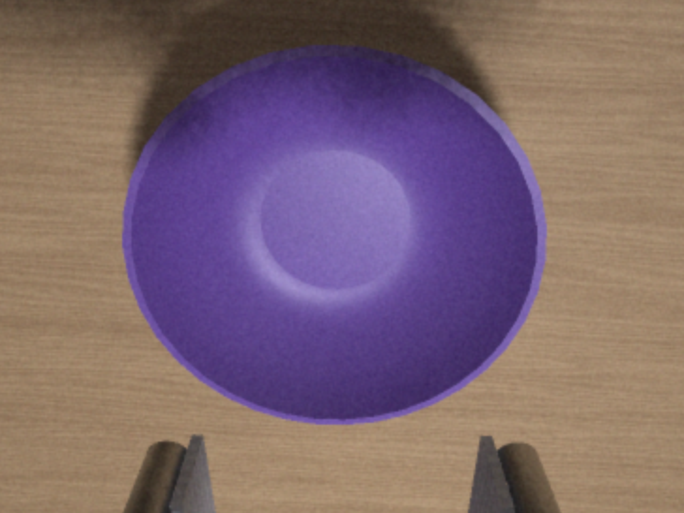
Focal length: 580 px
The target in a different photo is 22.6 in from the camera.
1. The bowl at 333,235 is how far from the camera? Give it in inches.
9.4 in.
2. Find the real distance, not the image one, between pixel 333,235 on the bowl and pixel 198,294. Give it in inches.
2.3 in.
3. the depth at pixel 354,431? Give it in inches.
11.5 in.
